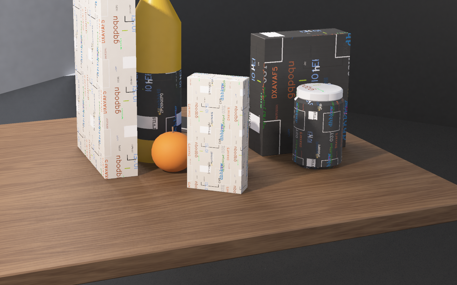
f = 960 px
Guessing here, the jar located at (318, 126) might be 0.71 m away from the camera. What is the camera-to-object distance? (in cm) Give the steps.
Physical size ≈ 14.6 cm
Edges: (317, 169), (319, 83)
Apparent size = √((319 − 317)² + (169 − 83)²) = 86 px
Depth = focal length × physical size ÷ apparent size = 960 × 14.6 ÷ 86 = 163.0 cm
